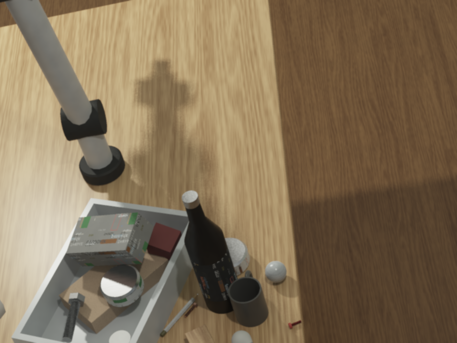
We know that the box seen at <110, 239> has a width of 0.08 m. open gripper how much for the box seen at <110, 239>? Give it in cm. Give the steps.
Physical size = 8.0 cm, as given
So the width is 8.0 cm.
